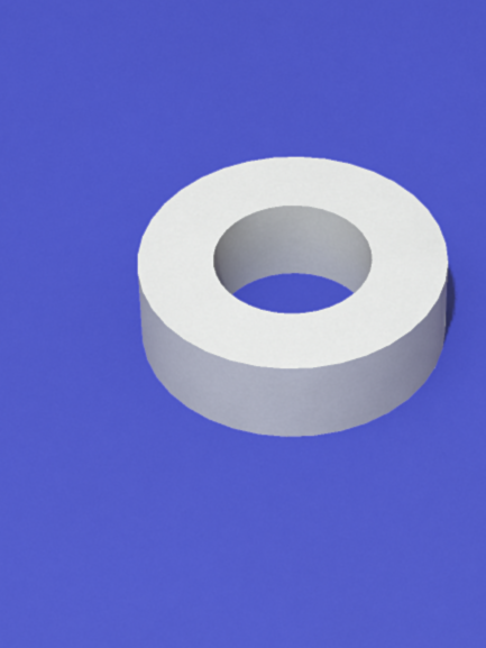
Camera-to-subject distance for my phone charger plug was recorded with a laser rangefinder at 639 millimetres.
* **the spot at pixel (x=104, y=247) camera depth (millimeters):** 587
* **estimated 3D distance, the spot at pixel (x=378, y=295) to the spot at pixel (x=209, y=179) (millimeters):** 49
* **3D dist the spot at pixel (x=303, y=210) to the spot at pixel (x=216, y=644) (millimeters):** 102
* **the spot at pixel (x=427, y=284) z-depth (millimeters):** 549
